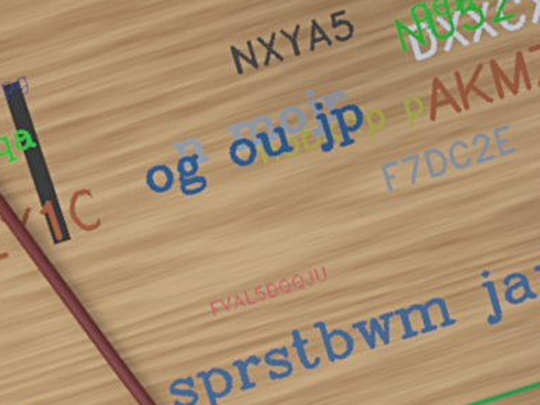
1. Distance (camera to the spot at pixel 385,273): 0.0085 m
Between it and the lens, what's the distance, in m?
It looks closer to 0.282 m, so I'd double-check that 0.0085 m.
